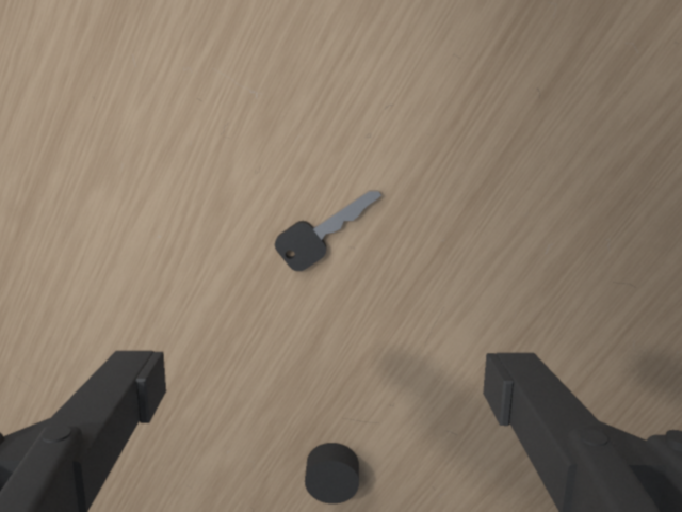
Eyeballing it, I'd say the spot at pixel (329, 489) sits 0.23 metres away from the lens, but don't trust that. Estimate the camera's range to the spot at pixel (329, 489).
~0.275 metres
